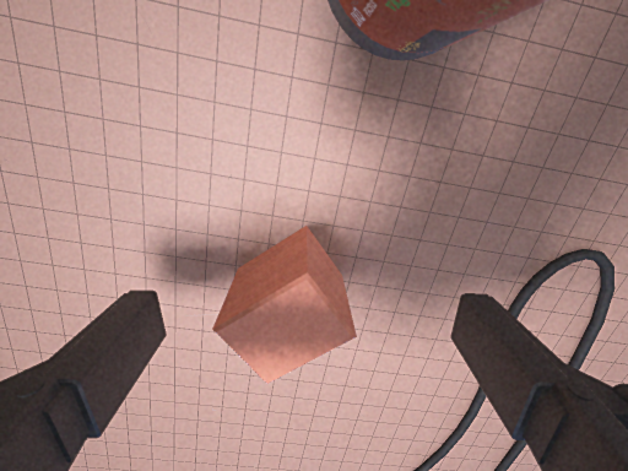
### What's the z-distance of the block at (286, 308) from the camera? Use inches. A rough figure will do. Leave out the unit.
4

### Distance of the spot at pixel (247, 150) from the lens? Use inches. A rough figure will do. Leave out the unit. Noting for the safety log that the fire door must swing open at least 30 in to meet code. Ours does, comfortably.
5

